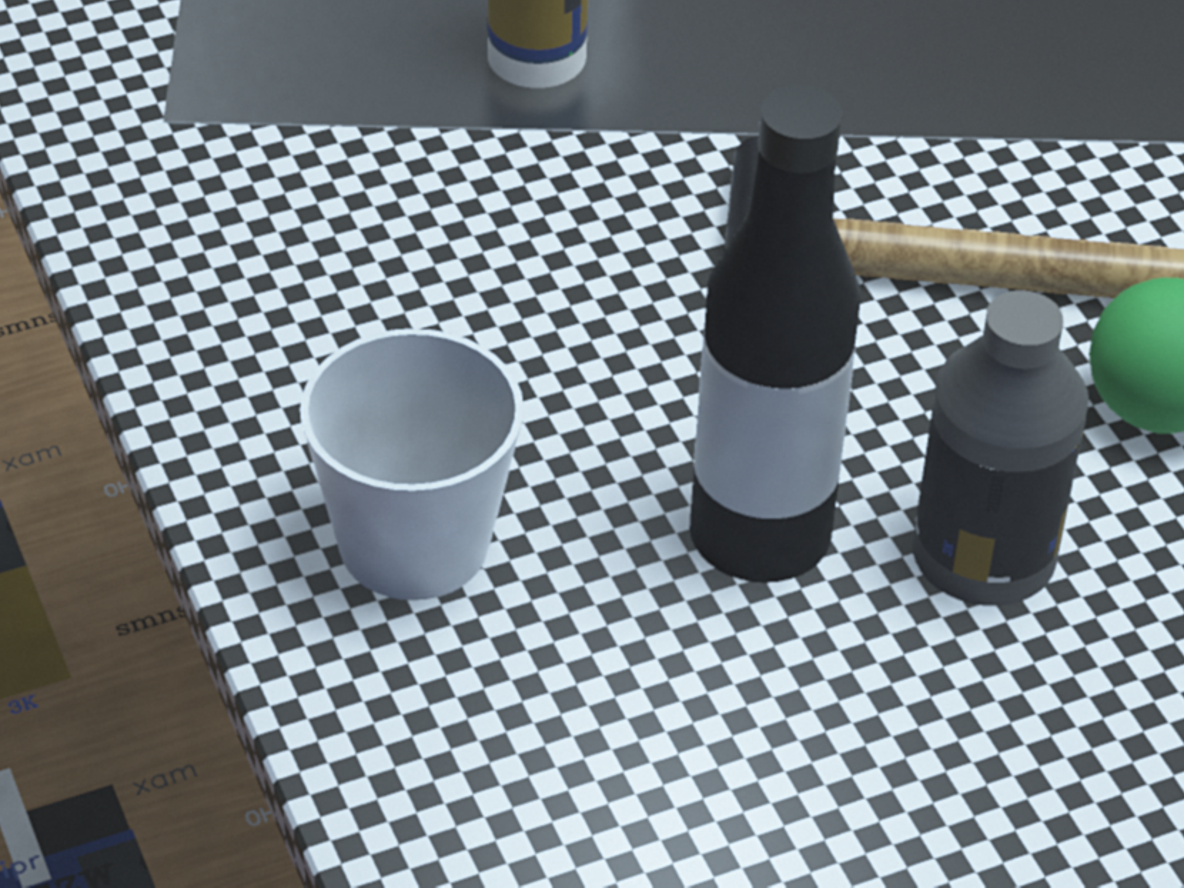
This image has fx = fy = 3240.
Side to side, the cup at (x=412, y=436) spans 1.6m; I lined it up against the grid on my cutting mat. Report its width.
I think there's been a mix-up: it looks like 0.08m, not 1.6m.
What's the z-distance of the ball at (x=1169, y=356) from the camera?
1.35m
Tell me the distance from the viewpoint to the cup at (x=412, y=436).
1.35m
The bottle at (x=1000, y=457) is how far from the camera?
1.27m
